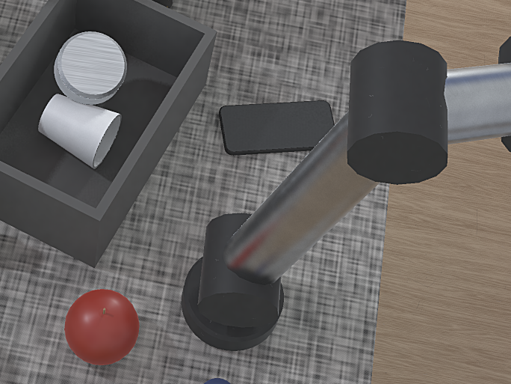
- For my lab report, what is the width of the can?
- Approximately 0.08 m
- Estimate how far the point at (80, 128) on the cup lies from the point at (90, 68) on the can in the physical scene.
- Approximately 0.07 m
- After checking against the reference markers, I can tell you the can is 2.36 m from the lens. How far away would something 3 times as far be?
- 7.08 m
